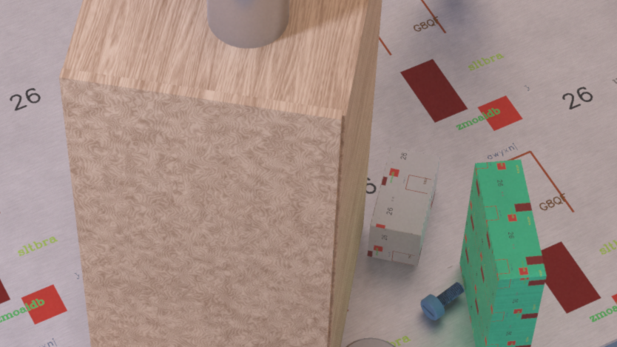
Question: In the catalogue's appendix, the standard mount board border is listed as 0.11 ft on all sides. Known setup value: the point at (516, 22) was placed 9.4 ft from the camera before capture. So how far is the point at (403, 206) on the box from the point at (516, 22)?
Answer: around 1.3 ft

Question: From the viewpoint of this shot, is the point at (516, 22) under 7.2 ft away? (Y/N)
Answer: N

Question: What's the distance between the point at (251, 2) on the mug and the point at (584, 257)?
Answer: around 2.7 ft

